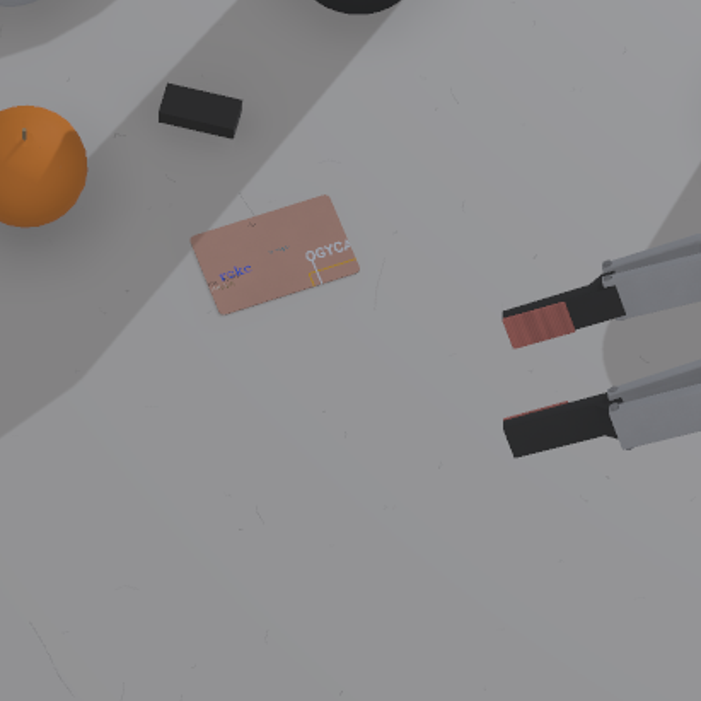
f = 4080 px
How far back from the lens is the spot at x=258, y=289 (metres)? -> It's roughly 2.33 m from the lens.
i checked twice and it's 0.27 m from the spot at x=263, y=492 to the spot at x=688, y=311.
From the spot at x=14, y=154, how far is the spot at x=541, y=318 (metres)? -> I get 0.37 m.
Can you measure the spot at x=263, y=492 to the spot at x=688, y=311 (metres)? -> 0.27 m, as you mentioned.
